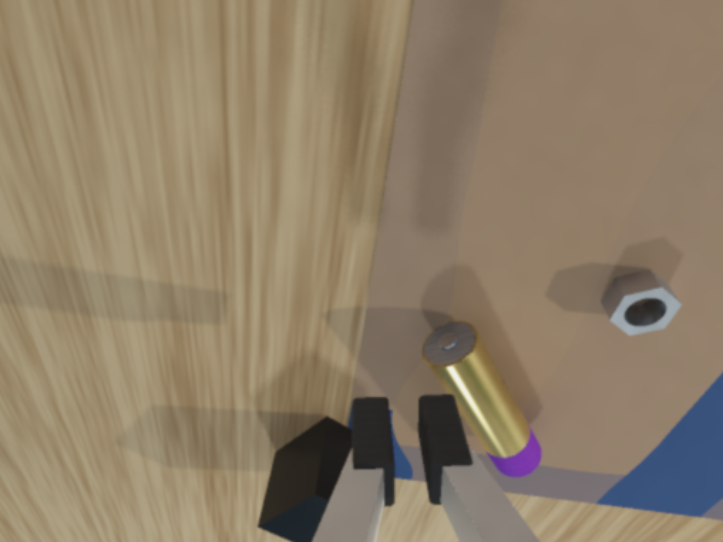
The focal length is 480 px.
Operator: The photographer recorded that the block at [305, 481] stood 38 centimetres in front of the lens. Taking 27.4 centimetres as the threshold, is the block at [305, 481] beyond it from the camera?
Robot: yes
